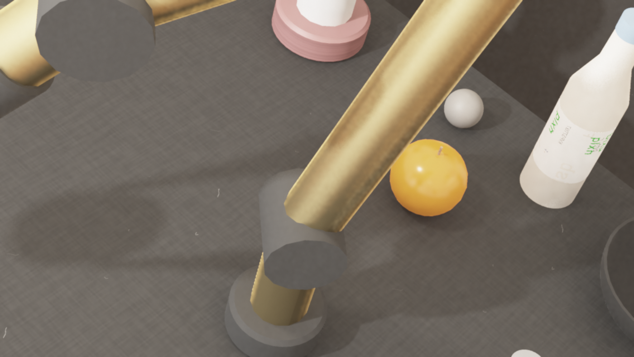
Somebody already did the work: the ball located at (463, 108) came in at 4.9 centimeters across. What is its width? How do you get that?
True size ≈ 4.9 cm (as stated)
No estimate is needed, so the answer is 4.9 cm.
